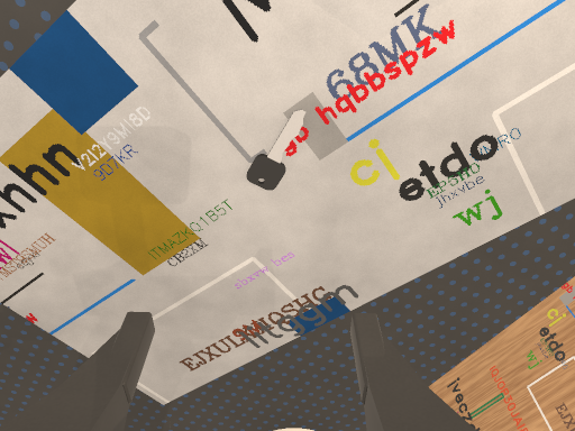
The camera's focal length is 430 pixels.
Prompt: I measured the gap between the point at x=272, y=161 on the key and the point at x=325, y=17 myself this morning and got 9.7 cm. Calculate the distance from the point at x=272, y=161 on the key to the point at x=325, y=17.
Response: 9.7 cm, going by the figure you gave.

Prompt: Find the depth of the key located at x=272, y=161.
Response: The camera is 29.9 cm from the key located at x=272, y=161.

